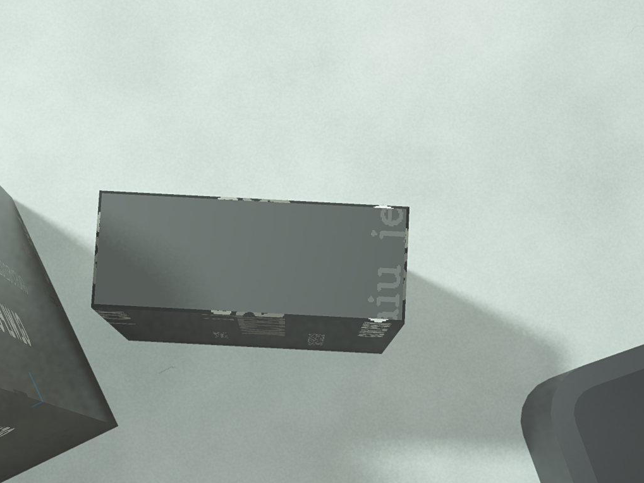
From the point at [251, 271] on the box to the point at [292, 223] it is 0.015 meters.
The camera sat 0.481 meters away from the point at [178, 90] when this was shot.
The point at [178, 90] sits 0.481 meters from the camera.
